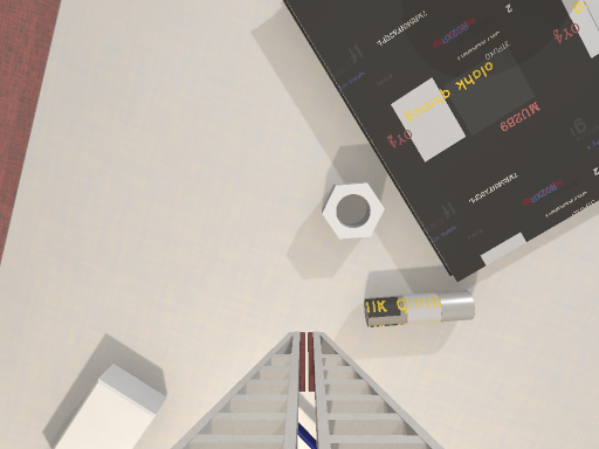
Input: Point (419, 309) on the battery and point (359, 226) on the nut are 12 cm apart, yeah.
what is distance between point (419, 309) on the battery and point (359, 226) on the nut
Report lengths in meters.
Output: 0.12 meters
